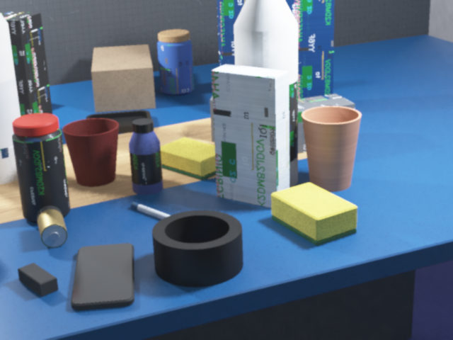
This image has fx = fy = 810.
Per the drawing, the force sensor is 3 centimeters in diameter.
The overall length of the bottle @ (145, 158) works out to 11 centimeters.
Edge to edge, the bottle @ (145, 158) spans 4 centimeters.
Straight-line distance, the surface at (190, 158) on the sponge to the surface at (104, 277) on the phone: 33 centimeters.
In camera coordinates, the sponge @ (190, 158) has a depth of 121 centimeters.
